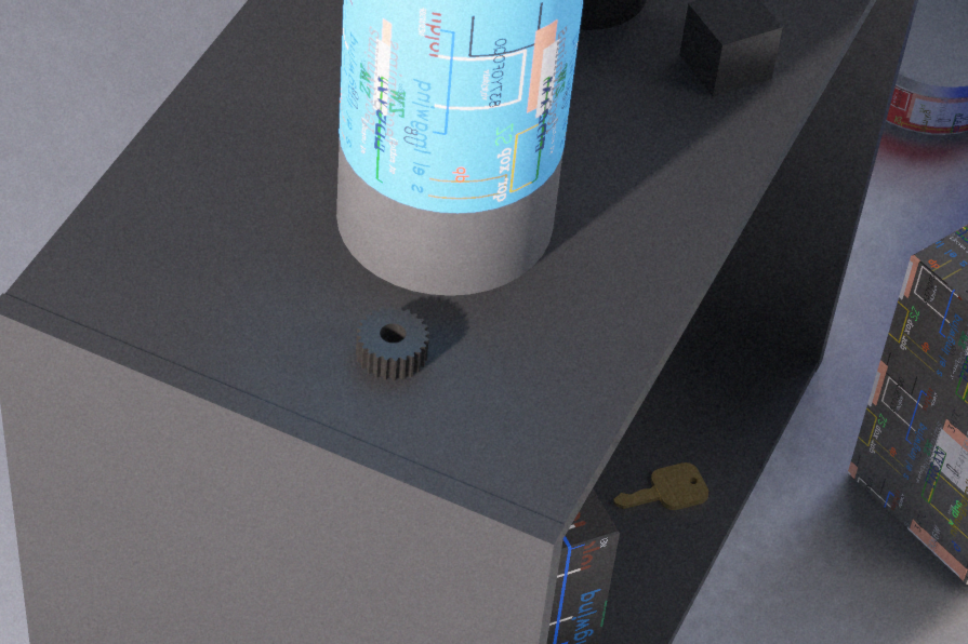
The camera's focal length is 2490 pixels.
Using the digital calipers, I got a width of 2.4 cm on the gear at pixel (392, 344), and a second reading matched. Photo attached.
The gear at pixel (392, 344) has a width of 2.4 cm.
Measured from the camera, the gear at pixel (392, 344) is 83.6 cm away.
